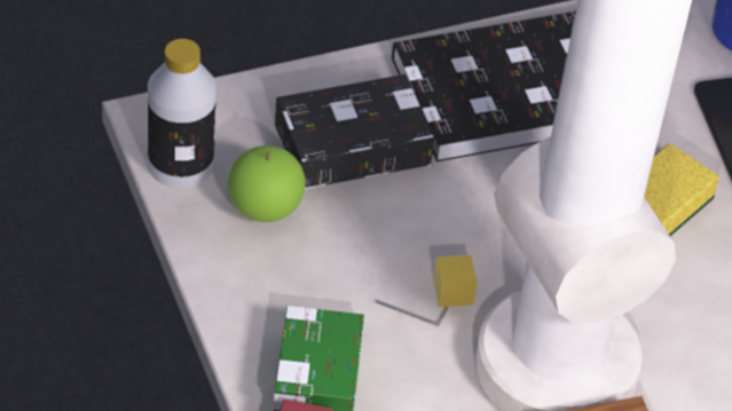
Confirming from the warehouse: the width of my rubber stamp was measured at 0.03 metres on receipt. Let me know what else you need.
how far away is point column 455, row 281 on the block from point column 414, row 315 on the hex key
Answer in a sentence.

My estimate is 0.05 metres.

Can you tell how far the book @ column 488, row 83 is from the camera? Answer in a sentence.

It's roughly 2.38 metres from the lens.

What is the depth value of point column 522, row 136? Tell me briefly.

Roughly 2.35 metres from the viewpoint.

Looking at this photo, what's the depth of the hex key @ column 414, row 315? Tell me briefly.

2.21 metres.

